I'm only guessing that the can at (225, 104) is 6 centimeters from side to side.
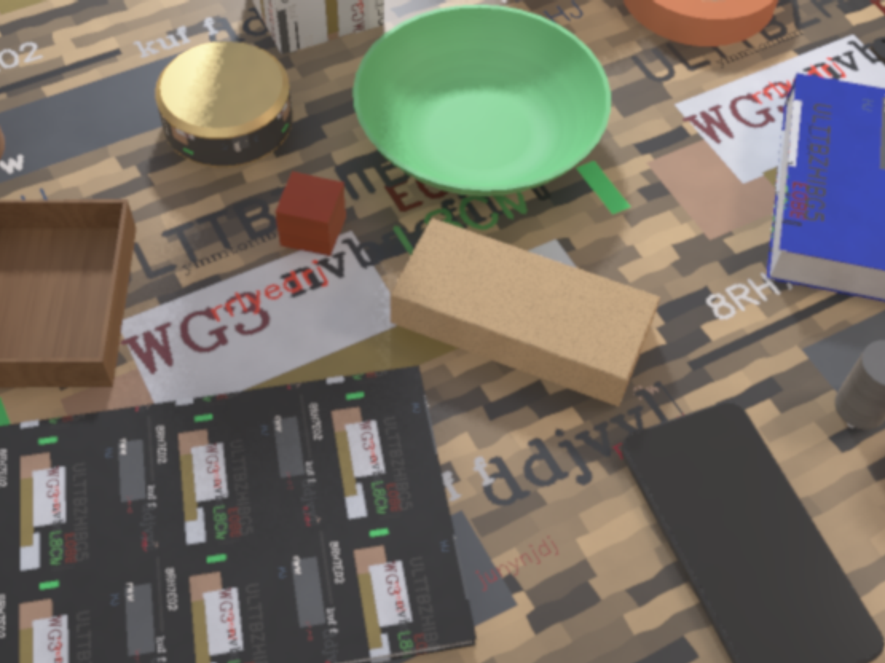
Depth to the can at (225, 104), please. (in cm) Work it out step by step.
True size ≈ 8.2 cm
Endpoints: (160, 115), (289, 93)
Size in pixels = √((289 - 160)² + (115 - 93)²) = 131 px
Focal length ≈ 1140 px
Depth = focal length · true size / size in pixels = 1140 · 8.2 / 131 = 71.4 cm
